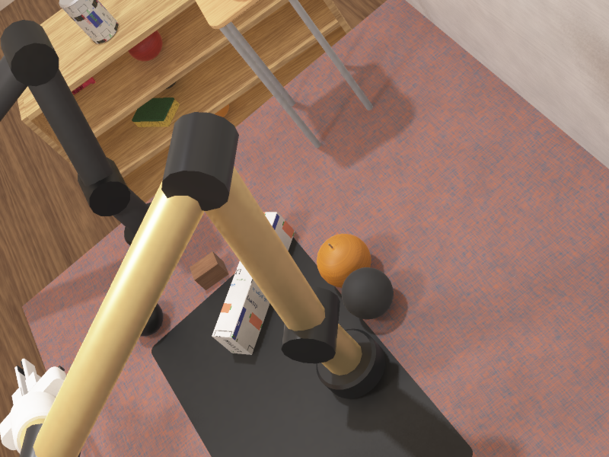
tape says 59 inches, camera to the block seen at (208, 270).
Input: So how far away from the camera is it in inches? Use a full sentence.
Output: The z-distance from the camera to the block seen at (208, 270) is 59 inches.
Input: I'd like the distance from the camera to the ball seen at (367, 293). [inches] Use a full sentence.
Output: The scene depth at the ball seen at (367, 293) is 51 inches.
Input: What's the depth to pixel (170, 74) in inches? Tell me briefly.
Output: Pixel (170, 74) is at a depth of 89 inches.
